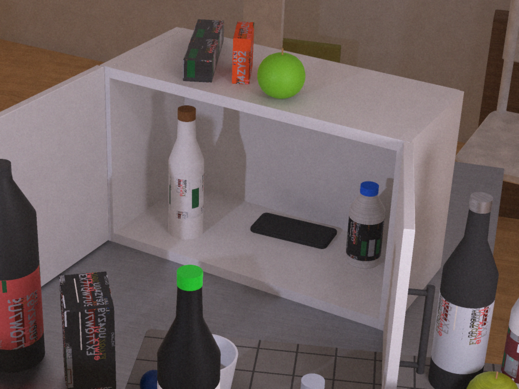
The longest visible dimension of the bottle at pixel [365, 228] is 0.15 meters.
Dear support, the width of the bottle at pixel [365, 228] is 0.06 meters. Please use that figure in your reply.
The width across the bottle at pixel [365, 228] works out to 0.06 meters.
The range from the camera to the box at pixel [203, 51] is 1.8 meters.
